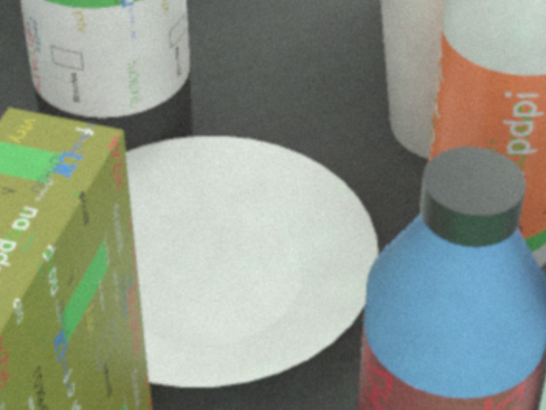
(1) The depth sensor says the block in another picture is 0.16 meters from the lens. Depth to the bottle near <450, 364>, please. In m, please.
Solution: 0.381
